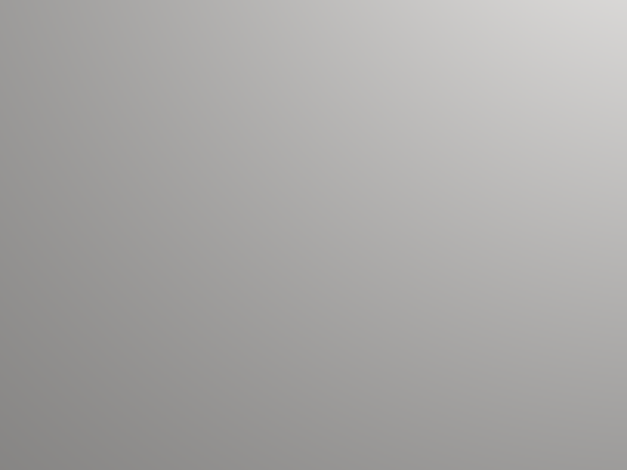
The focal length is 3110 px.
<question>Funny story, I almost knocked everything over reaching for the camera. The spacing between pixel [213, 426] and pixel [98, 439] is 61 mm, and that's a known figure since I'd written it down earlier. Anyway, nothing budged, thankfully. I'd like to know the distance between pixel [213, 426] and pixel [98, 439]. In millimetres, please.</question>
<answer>61 mm.</answer>
